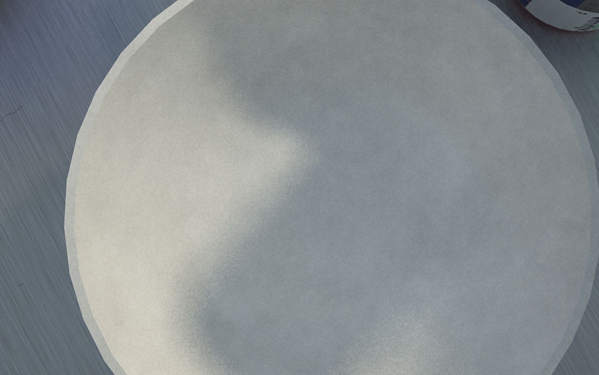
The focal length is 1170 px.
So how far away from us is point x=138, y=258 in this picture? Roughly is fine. About 38 cm.
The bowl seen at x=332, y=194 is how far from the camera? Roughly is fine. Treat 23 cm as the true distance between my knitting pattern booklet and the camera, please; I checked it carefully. That's 40 cm.
